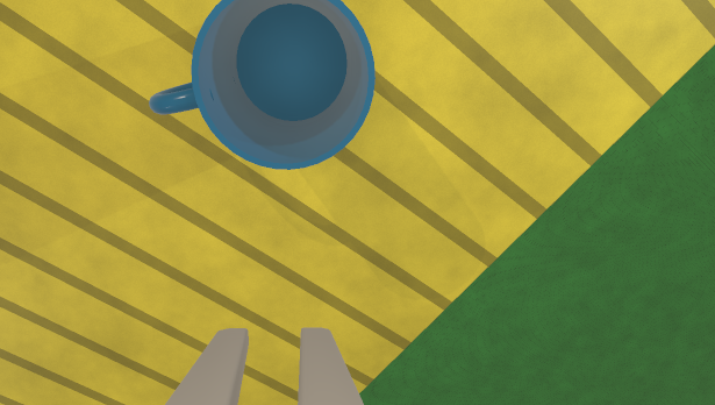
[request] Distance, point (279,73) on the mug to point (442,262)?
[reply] 20 centimetres
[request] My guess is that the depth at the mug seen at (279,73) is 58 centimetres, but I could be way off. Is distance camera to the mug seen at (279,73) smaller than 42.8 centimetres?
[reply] yes
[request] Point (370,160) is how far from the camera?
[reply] 31.1 centimetres
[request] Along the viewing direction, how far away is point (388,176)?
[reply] 31.8 centimetres
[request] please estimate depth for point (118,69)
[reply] 26.6 centimetres
